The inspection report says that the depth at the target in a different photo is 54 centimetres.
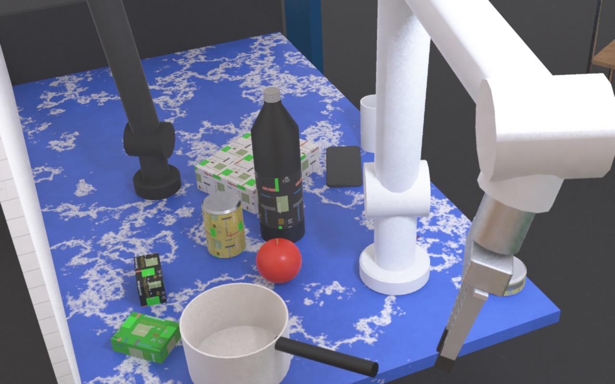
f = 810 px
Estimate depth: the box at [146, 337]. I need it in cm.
132.4
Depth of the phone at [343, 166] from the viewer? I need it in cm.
176.8
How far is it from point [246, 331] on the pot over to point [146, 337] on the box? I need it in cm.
16.5
